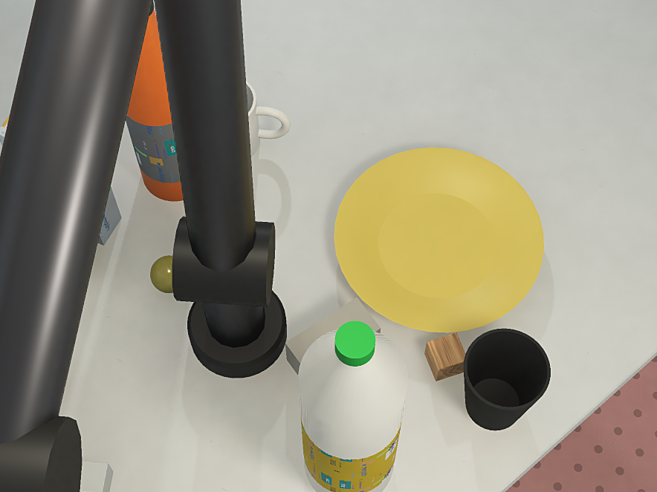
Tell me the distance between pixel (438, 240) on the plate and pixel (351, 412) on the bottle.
About 38.5cm.
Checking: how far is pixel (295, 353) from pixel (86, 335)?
It's about 22.7cm.
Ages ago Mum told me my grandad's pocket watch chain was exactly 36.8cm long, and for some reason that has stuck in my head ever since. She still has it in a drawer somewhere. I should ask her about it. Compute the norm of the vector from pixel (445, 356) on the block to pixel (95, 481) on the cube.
roughly 35.9cm
